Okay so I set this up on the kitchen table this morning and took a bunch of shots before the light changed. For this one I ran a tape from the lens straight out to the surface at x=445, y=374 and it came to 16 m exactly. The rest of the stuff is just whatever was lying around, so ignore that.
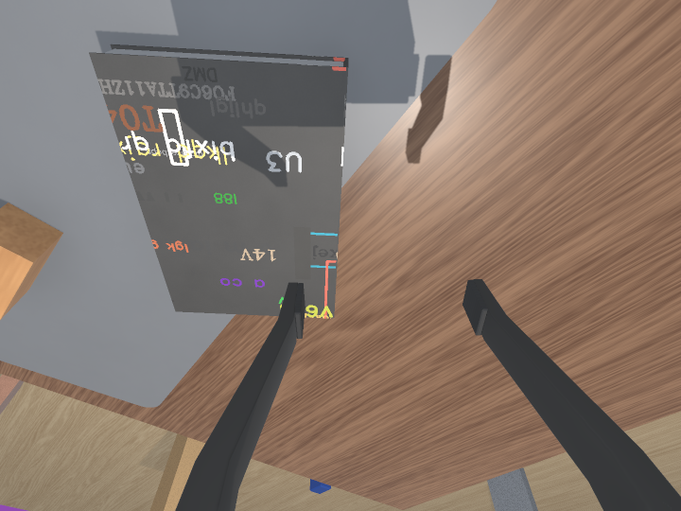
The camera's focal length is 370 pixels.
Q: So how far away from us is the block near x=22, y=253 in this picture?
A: 10 in.
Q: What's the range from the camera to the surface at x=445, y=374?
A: About 15.5 in, going by the photo. Is 16 m a typo?
